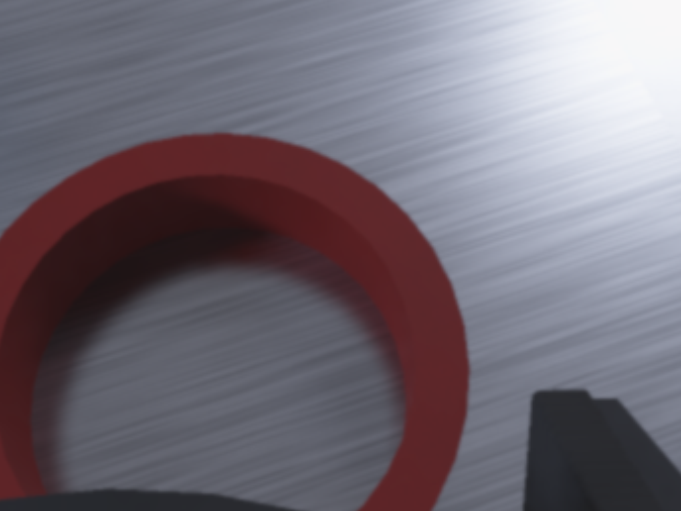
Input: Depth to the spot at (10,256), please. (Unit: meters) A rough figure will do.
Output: 0.18
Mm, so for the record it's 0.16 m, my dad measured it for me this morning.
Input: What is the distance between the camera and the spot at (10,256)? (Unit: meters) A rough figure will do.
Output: 0.16
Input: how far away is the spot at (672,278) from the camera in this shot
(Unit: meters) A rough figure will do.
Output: 0.18
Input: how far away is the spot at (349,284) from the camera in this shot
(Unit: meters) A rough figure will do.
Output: 0.18
